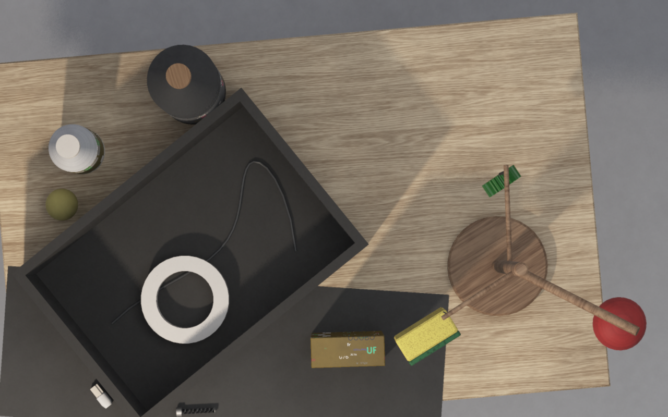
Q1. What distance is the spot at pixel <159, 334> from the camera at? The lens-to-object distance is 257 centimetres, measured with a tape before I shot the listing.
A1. 257 centimetres

